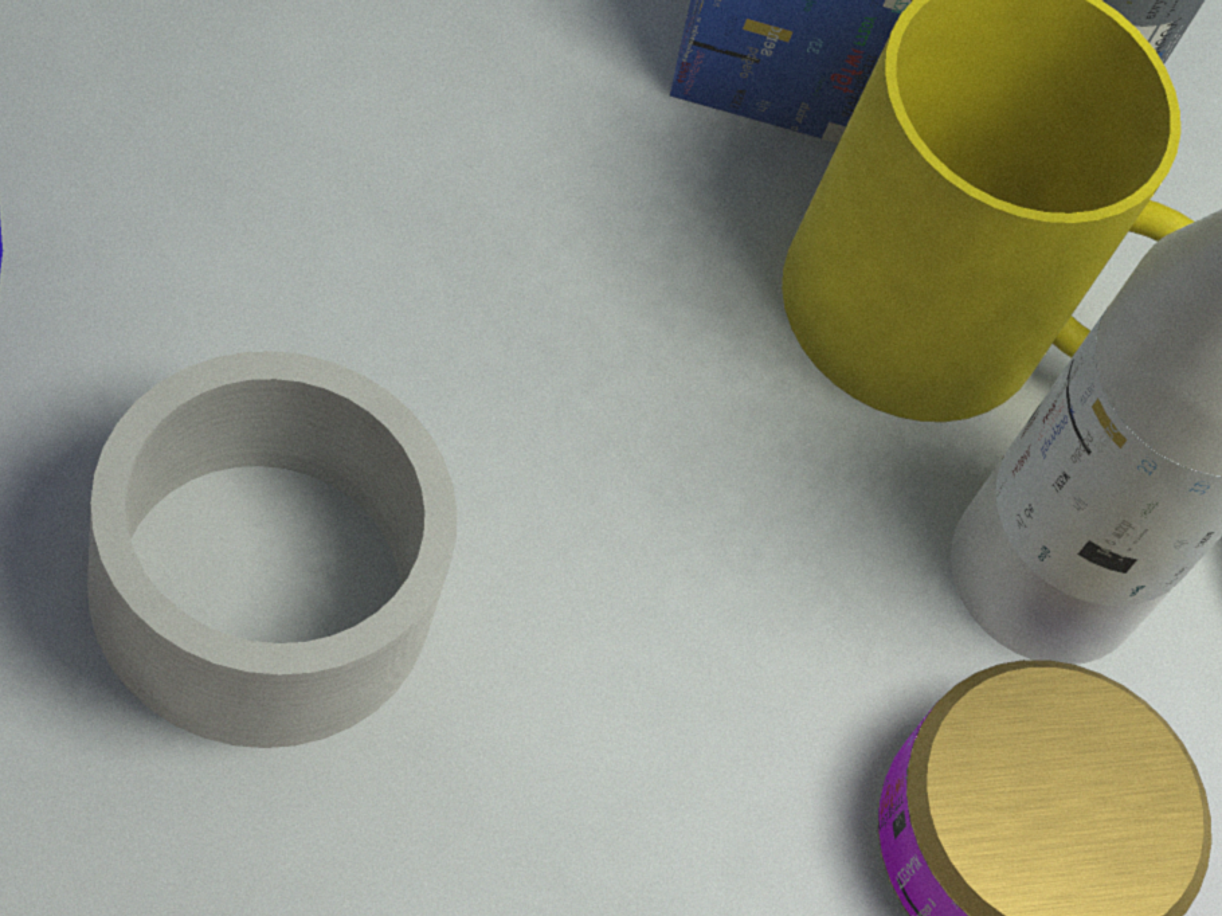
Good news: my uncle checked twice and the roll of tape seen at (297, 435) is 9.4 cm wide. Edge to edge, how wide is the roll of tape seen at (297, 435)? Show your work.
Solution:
Physical size = 9.4 cm (as stated)
So the width is 9.4 cm.
